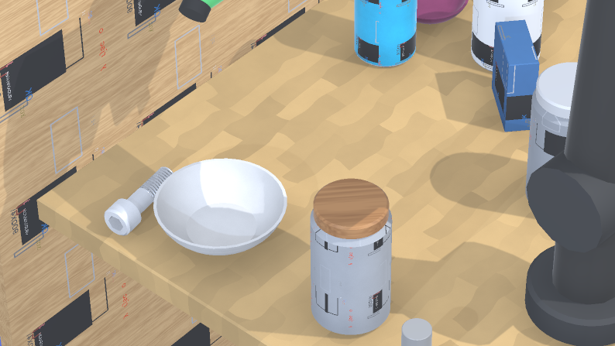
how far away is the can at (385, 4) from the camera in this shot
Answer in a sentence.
It's roughly 2.21m from the lens.
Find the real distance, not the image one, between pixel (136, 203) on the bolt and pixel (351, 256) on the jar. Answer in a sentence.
My estimate is 0.27m.
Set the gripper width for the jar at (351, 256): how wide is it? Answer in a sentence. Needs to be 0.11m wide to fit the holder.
My estimate is 0.07m.
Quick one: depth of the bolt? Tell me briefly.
2.06m from the camera.
